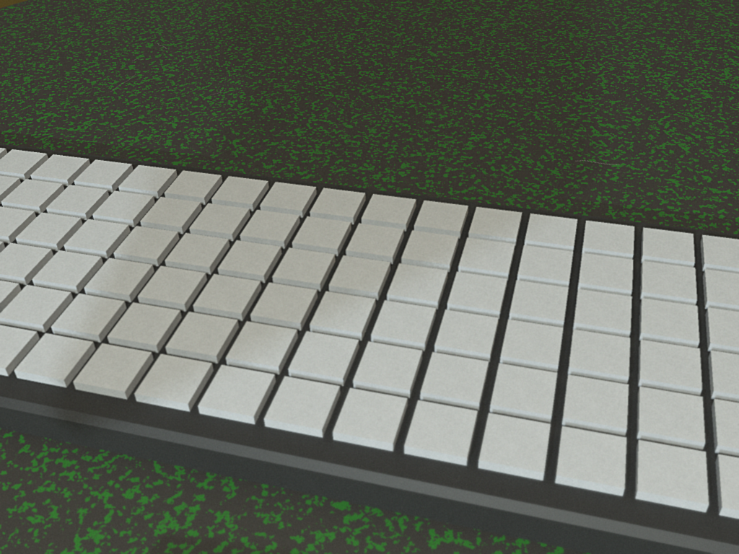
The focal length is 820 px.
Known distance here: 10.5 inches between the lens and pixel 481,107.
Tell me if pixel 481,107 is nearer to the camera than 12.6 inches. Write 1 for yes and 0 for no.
1
